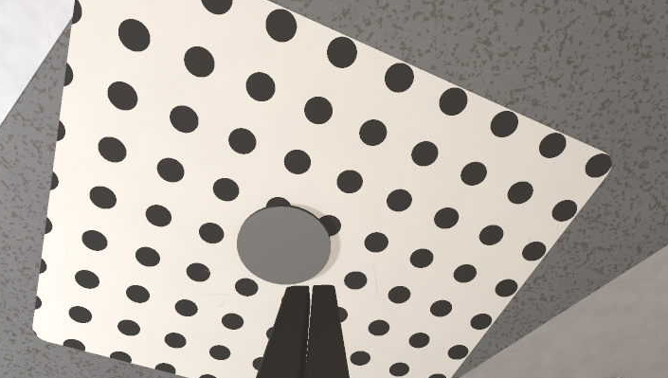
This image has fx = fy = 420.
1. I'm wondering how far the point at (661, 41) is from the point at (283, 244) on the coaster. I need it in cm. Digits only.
34.3
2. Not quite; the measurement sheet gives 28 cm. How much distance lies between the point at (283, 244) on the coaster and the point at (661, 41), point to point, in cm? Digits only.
28
